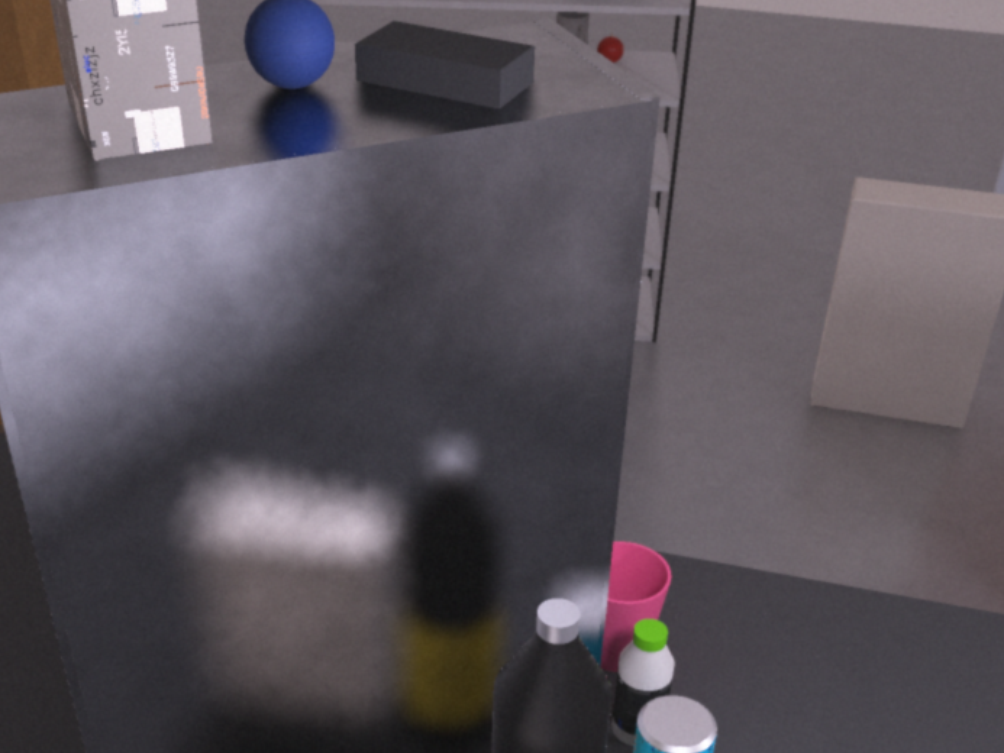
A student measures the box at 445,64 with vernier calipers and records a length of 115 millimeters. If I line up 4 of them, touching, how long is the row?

460 millimeters

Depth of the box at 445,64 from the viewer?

819 millimeters

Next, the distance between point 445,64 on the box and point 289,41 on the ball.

96 millimeters

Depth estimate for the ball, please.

804 millimeters

